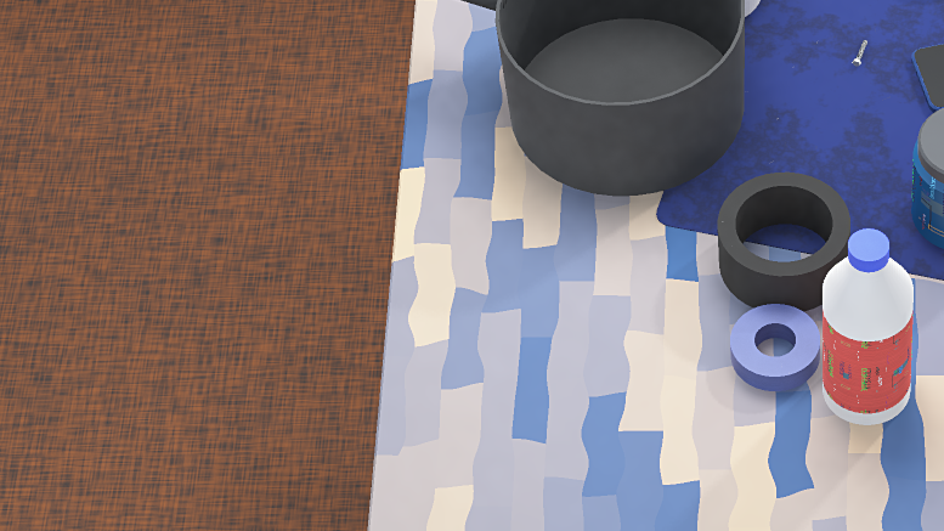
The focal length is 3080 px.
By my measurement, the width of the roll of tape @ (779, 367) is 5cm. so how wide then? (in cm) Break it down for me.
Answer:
Actual size = 5.0 cm (from the question)
No estimate is needed, so the answer is 5.0 cm.
